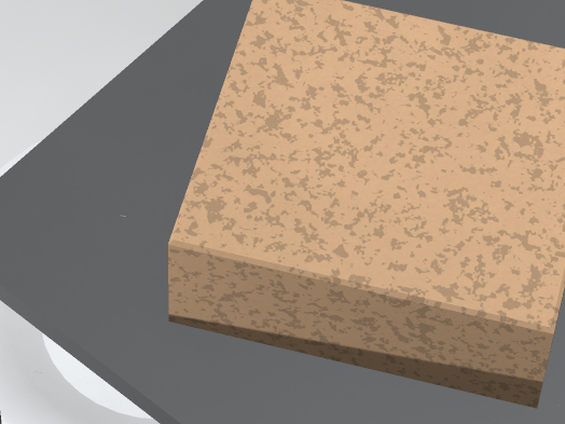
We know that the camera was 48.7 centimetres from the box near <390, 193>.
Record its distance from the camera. 48.7 centimetres.
